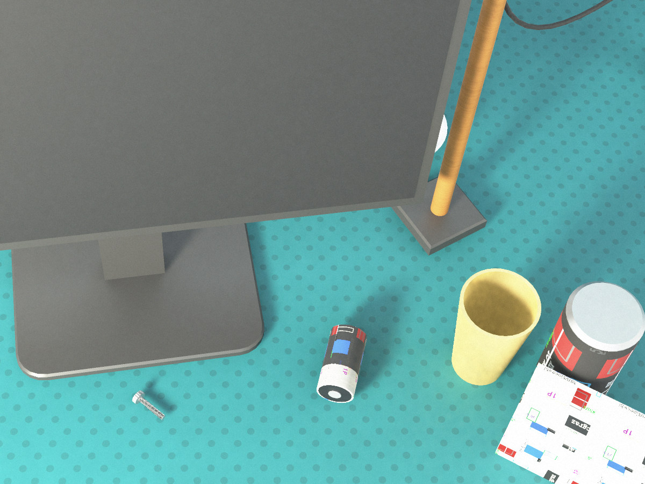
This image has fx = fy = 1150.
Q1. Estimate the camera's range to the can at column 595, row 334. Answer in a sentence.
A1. The depth of the can at column 595, row 334 is 92.6 cm.

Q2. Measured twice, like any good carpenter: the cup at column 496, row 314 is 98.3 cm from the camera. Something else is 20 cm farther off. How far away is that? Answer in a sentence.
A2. Going by the figure you gave, it's 118.3 cm.

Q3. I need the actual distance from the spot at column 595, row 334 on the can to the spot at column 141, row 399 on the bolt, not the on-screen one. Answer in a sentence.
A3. As the crow flies, the spot at column 595, row 334 on the can to the spot at column 141, row 399 on the bolt is 37.3 cm.

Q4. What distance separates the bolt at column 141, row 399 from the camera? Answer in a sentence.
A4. Measured from the camera, the bolt at column 141, row 399 is 95.6 cm away.

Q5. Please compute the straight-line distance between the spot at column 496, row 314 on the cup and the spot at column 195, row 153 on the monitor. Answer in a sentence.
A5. From the spot at column 496, row 314 on the cup to the spot at column 195, row 153 on the monitor it is 29.8 cm.

